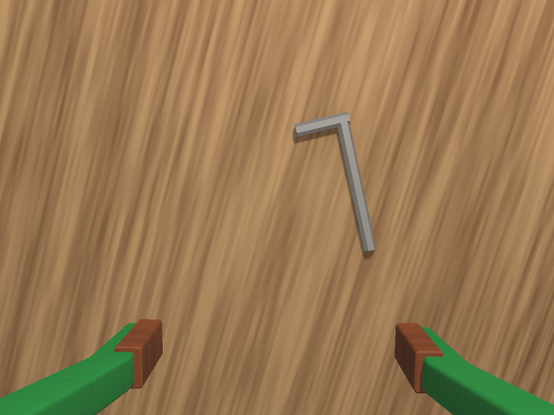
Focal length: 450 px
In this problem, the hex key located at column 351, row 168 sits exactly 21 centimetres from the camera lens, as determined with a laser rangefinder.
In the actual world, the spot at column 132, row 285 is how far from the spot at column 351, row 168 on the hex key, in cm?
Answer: 11.9
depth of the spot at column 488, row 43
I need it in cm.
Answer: 21
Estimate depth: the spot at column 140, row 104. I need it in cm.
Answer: 21
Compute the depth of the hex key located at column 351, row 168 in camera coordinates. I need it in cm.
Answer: 21
